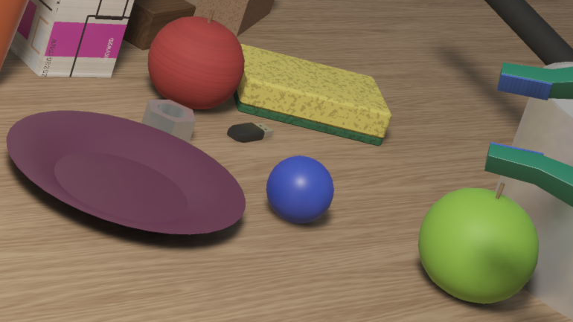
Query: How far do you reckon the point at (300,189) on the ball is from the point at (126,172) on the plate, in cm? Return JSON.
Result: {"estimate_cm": 10.9}
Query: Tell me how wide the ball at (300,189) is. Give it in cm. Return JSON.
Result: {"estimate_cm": 4.2}
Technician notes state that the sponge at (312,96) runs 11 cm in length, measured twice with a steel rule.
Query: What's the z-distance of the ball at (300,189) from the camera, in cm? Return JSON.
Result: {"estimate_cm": 92.7}
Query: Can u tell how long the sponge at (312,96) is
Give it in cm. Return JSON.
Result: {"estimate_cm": 11}
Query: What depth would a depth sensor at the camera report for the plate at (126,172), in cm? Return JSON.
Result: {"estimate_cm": 94.1}
